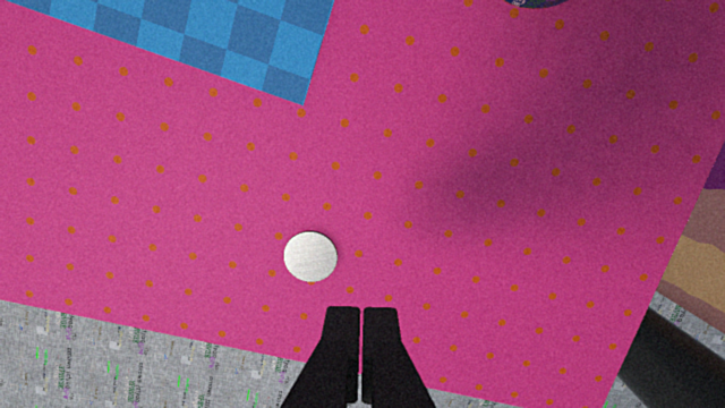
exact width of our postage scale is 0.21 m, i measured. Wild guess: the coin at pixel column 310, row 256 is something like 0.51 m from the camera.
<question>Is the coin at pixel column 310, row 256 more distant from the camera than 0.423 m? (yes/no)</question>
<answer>no</answer>
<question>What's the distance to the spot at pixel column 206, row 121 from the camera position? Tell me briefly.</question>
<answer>About 0.156 m.</answer>
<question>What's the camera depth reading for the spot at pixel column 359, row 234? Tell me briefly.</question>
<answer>It's about 0.166 m away.</answer>
